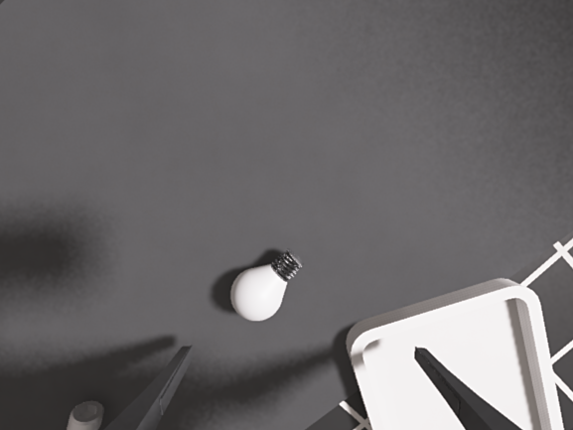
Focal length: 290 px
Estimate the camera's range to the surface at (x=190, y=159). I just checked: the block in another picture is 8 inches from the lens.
Roughly 5.6 inches.
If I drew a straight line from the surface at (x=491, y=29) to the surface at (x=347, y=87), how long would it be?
Roughly 2.9 inches.
